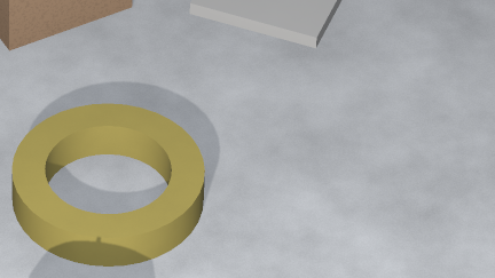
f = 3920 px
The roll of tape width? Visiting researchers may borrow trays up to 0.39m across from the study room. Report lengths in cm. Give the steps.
Distance ≈ 233.9 cm
Opposite edges: (12, 184), (203, 184)
Apparent size = 203 - 12 = 191 px
Actual size = distance * apparent size / focal length = 233.9 * 191 / 3920 = 11.4 cm
